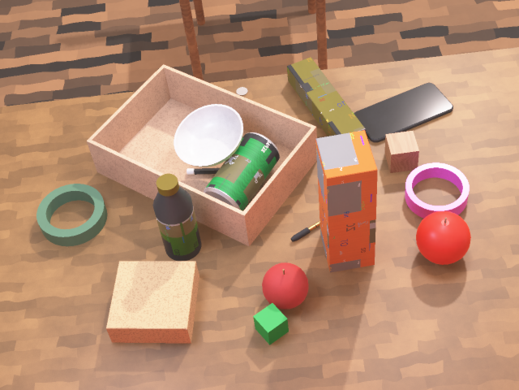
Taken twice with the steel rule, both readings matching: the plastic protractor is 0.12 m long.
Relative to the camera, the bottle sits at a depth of 1.23 m.
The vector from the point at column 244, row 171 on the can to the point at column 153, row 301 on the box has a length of 0.24 m.
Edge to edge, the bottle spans 0.05 m.
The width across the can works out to 0.06 m.
